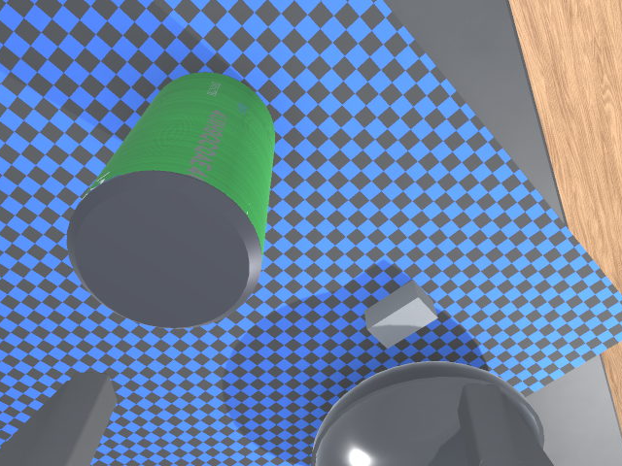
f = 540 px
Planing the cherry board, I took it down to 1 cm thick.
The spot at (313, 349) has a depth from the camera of 38 cm.
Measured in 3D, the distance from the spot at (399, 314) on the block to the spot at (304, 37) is 17 cm.
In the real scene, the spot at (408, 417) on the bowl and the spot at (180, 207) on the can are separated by 30 cm, point to point.
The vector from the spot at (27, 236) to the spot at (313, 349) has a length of 19 cm.
